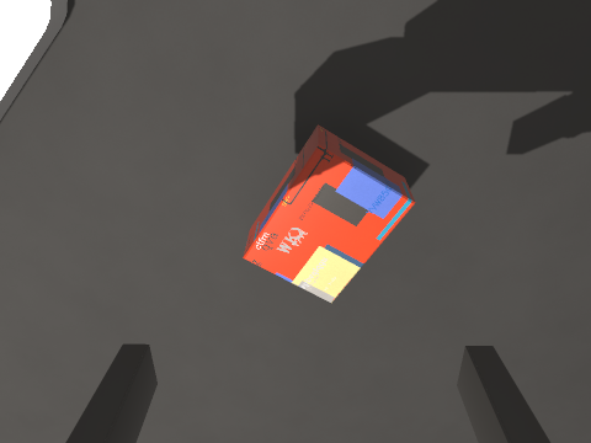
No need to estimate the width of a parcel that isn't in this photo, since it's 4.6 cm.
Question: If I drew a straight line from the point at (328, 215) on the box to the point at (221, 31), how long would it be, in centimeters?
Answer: ~9.6 cm

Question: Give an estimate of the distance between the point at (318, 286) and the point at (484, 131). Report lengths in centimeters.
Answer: ~11.2 cm

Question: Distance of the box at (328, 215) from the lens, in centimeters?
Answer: ~21.3 cm

